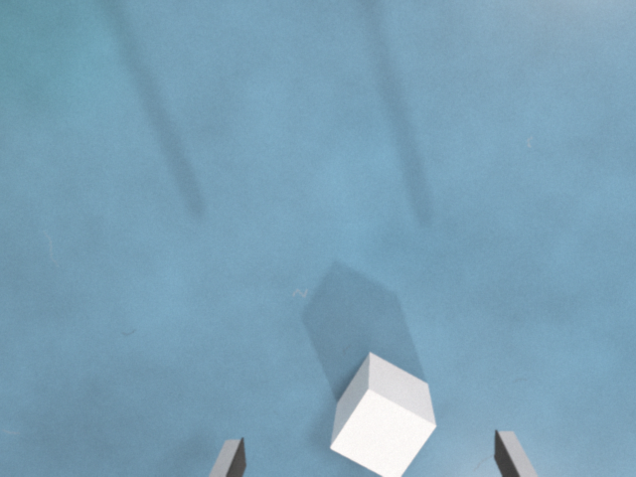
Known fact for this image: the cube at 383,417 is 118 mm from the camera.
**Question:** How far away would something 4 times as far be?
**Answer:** 472 mm

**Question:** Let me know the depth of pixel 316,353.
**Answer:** 140 mm

